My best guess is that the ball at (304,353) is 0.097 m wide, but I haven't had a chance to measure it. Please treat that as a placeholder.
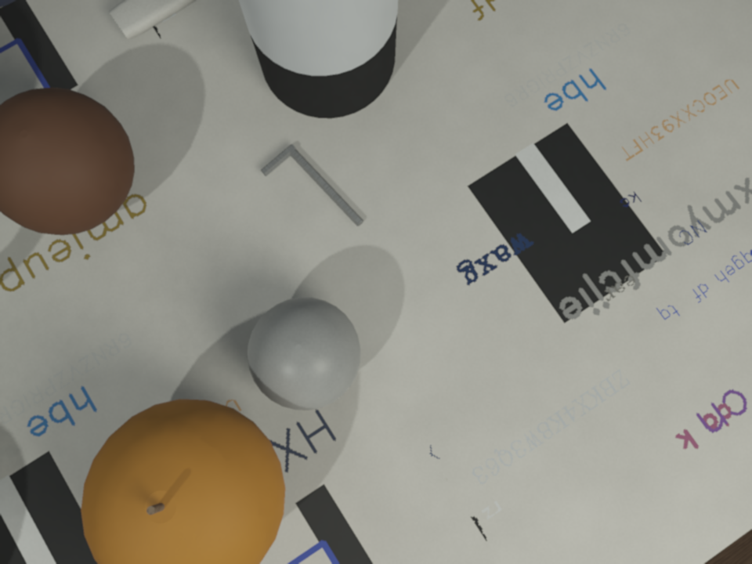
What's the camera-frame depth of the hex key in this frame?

About 0.313 m from the camera.

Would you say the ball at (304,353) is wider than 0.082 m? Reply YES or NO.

NO

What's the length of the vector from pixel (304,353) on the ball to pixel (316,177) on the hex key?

Somewhere around 0.088 m.

